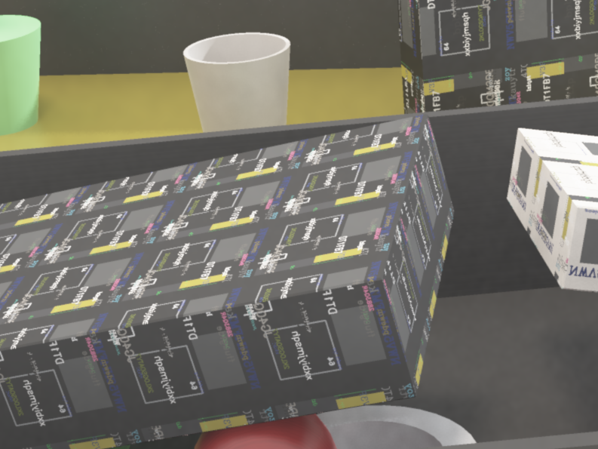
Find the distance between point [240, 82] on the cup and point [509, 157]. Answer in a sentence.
That's roughly 29.4cm.
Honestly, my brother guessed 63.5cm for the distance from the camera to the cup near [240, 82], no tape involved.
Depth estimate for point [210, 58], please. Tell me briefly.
About 127.8cm from the camera.
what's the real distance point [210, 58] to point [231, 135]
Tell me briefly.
Somewhere around 31.7cm.
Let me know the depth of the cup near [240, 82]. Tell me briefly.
Depth: 121.8cm.
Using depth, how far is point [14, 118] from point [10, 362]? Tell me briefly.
69.9cm
